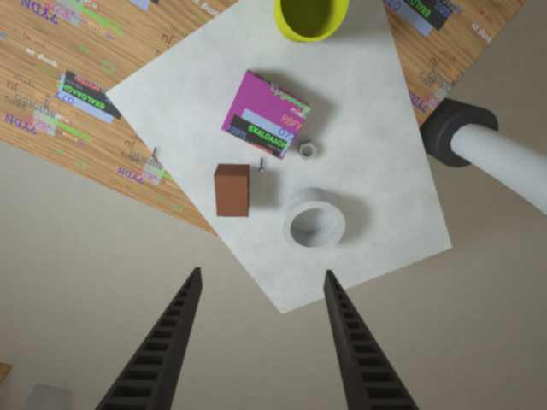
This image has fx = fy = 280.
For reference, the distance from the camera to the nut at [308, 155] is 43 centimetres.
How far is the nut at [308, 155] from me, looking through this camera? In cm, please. 43 centimetres
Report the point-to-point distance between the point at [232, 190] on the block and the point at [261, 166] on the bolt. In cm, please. 6 centimetres
